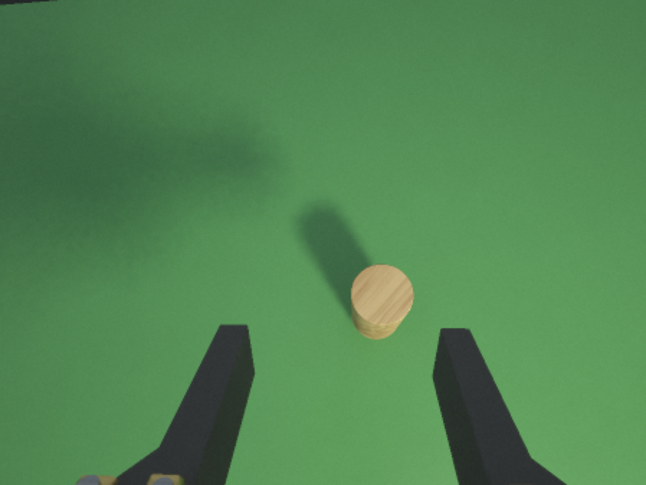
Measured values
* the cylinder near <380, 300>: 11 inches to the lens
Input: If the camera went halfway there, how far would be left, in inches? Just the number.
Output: 5.5
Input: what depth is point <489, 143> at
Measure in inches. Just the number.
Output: 16.6
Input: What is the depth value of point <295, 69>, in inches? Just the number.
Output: 18.9
